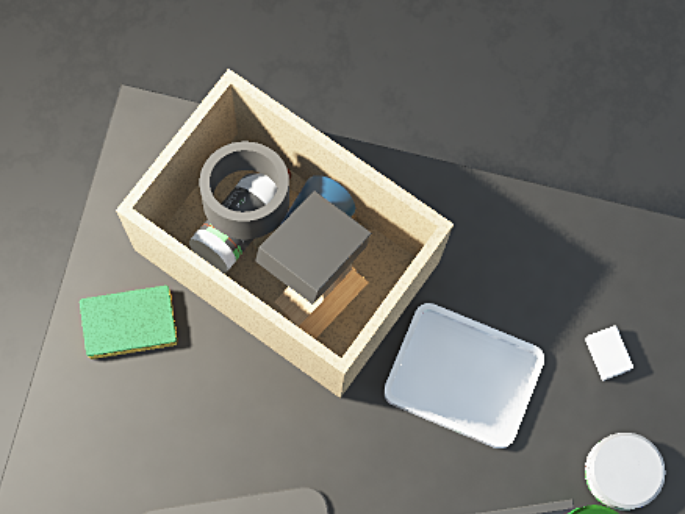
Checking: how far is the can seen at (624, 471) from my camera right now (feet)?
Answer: about 5.2ft
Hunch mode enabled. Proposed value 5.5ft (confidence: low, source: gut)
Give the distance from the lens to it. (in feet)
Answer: about 5.2ft
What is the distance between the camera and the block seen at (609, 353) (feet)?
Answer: about 5.3ft
